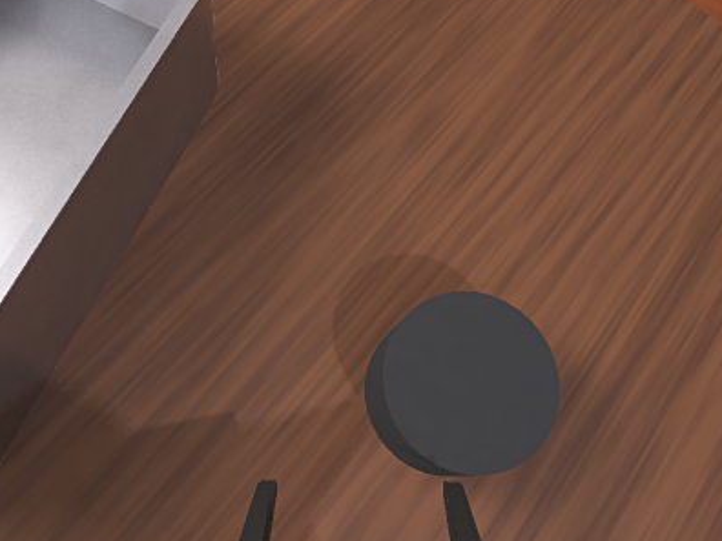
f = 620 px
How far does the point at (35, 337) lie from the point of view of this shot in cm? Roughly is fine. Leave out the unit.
16

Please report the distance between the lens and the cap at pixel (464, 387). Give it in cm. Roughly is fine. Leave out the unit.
17

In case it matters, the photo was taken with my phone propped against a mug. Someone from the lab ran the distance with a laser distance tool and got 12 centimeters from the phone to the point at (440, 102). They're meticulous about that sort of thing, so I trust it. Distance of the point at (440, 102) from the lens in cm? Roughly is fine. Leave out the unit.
12

